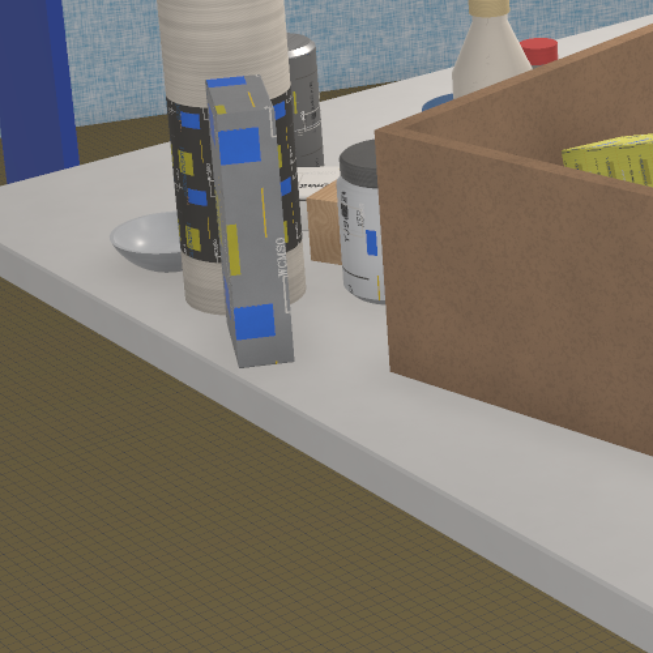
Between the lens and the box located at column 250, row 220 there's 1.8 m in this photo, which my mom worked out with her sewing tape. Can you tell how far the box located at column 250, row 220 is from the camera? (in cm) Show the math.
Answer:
Depth ≈ 180.0 cm, as given
There's nothing to calculate: the depth is 180.0 cm.
